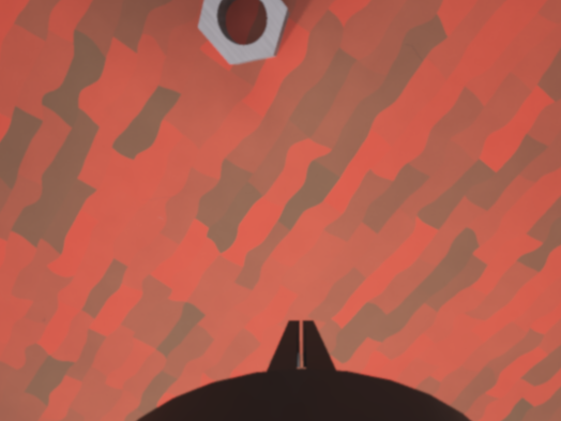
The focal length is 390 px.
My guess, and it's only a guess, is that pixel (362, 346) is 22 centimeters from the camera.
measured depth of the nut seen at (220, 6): 16 centimeters
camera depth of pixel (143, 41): 18.1 centimeters
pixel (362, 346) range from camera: 23 centimeters
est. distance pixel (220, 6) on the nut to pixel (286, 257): 12.3 centimeters
